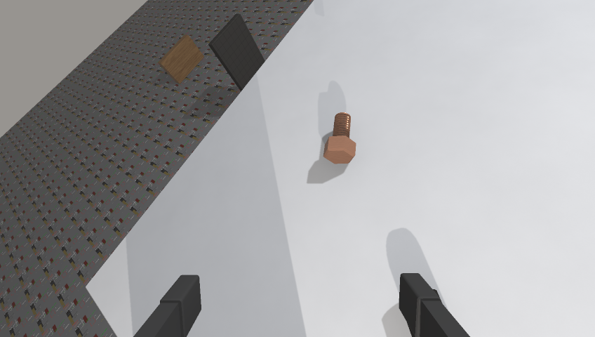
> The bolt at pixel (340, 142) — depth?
approximately 11in
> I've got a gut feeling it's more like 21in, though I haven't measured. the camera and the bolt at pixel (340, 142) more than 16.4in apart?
no
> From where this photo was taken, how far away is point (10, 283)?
approximately 68.8in
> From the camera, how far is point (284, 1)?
approximately 94.6in
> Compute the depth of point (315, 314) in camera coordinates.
approximately 9.2in
